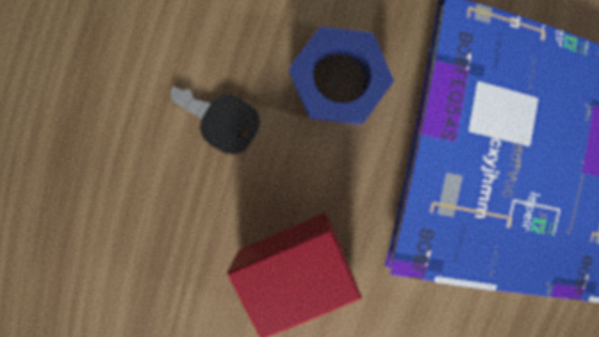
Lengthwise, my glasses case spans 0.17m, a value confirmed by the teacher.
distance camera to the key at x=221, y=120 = 0.209m.
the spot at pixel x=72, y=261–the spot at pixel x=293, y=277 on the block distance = 0.12m.
